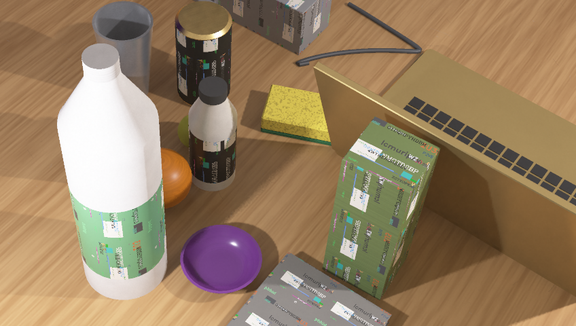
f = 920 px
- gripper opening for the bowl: 3 in
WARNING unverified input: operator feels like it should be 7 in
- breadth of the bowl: 3 in
